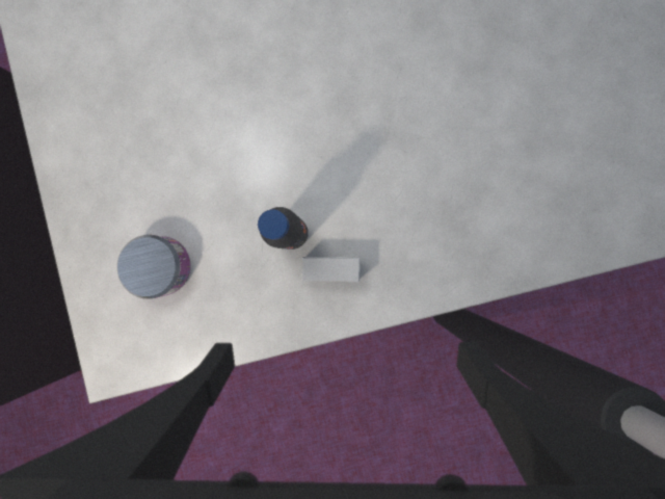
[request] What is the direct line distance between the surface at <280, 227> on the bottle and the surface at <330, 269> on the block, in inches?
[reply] approximately 4.2 in
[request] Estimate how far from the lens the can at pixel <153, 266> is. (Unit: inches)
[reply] approximately 14.5 in
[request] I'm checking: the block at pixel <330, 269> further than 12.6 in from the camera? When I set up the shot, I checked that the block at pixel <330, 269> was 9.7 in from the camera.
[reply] no
